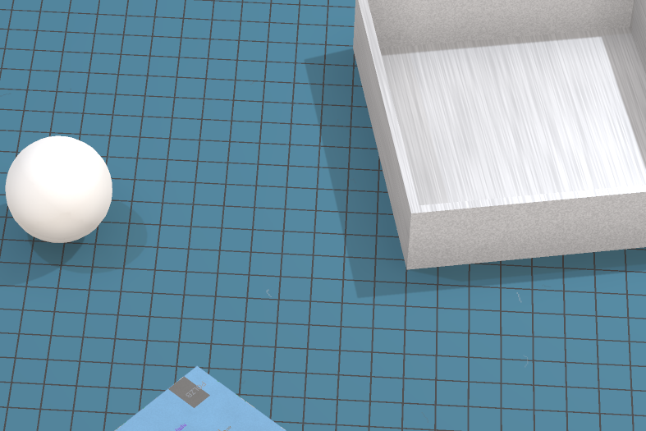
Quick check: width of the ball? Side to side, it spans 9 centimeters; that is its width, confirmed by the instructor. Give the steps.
True size ~ 9.0 cm, as given
There's nothing to calculate: the width is 9.0 cm.
